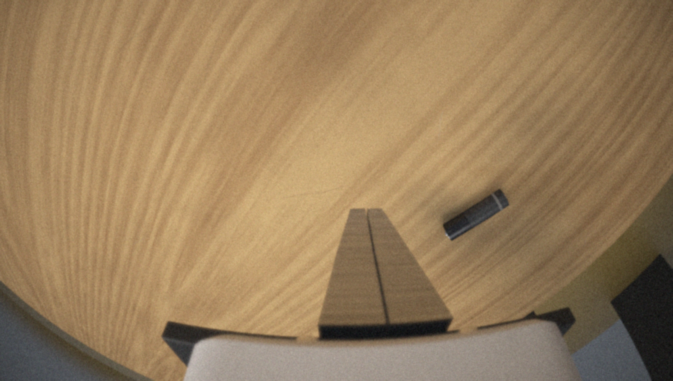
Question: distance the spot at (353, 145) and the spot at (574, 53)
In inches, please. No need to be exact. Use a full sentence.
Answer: The straight-line distance between the spot at (353, 145) and the spot at (574, 53) is 6 inches.

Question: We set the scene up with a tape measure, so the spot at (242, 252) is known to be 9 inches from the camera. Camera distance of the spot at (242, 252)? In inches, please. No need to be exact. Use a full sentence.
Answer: Seen from the camera, the spot at (242, 252) lies at a depth of 9 inches.

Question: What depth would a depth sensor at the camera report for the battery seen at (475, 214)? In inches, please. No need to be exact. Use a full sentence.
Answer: The z-distance from the camera to the battery seen at (475, 214) is 8 inches.

